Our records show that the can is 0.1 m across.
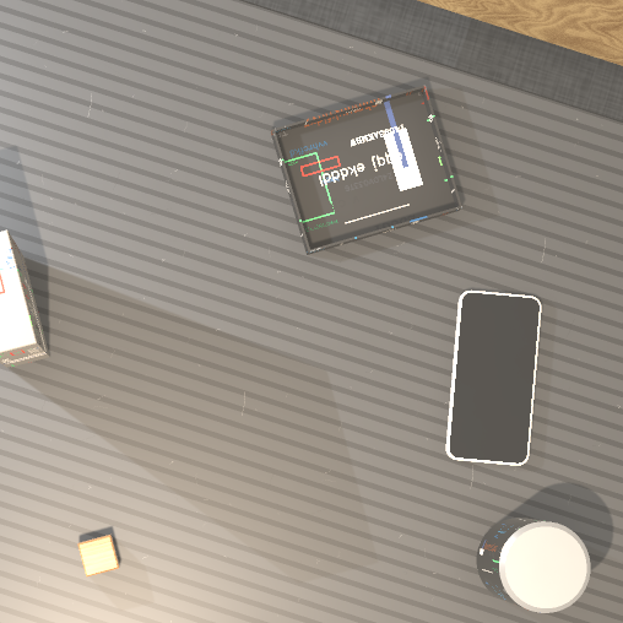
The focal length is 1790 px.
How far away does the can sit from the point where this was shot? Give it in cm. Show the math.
Real size ≈ 10.0 cm (as stated)
Endpoints: (524, 607), (542, 520)
Size in the image = √((542 - 524)² + (607 - 520)²) = 89 px
Distance from the camera = focal length × real size / size in the image = 1790 × 10.0 / 89 = 201.1 cm
